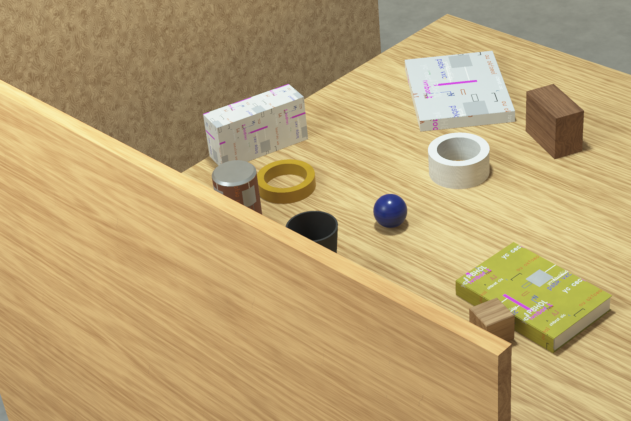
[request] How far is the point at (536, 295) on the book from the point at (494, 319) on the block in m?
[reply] 0.1
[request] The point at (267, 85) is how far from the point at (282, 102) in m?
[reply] 0.42
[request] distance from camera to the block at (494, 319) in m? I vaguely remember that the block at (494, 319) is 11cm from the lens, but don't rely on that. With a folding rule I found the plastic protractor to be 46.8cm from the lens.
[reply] 1.78
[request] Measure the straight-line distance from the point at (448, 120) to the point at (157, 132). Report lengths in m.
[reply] 0.59
